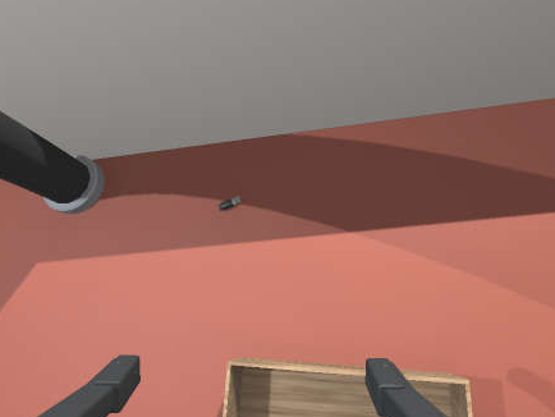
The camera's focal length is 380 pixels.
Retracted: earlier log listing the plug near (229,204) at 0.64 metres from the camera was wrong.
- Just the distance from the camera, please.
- ~0.52 metres
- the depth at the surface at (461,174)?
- ~0.498 metres
